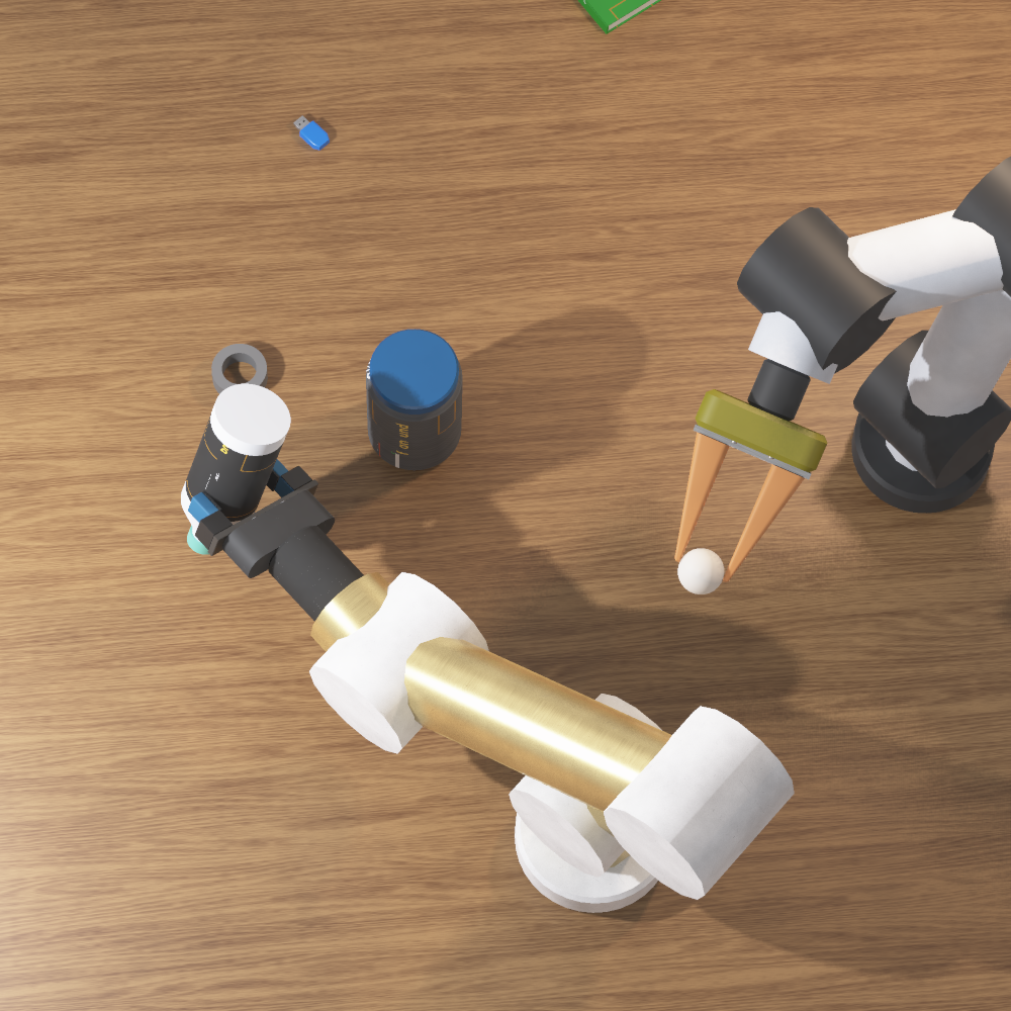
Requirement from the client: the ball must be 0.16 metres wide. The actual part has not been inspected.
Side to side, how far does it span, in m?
0.04

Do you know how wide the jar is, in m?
0.08

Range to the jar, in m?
3.28

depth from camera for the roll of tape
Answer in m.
3.43

